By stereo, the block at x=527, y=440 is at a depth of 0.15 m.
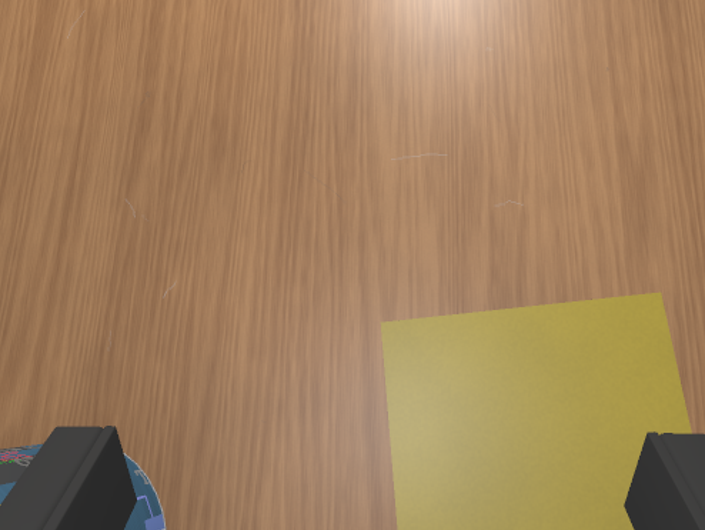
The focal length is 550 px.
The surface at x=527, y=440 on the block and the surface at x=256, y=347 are 0.14 m apart.
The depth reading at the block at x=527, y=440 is 0.15 m.
